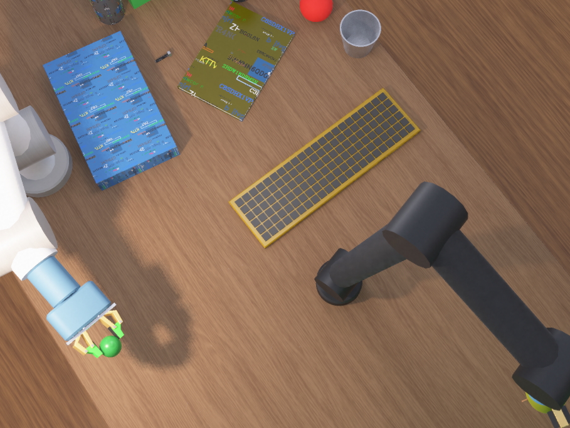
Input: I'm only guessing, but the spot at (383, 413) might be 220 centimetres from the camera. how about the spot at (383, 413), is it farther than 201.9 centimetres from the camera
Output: nope
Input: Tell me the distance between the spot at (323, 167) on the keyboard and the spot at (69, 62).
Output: About 61.3 centimetres apart.
